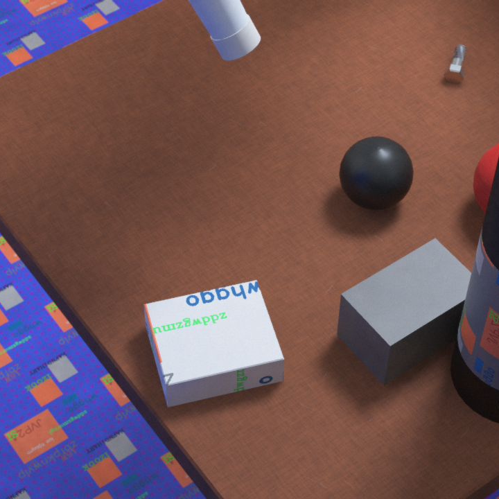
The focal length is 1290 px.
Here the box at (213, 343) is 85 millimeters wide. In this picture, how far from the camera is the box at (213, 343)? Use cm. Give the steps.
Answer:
Actual span = 8.5 cm, as given
Edge pixels: (154, 356), (273, 329)
Span in the image = √((273 − 154)² + (356 − 329)²) = 122 px
Distance from the camera = focal length × actual span / span in the image = 1290 × 8.5 / 122 = 89.9 cm
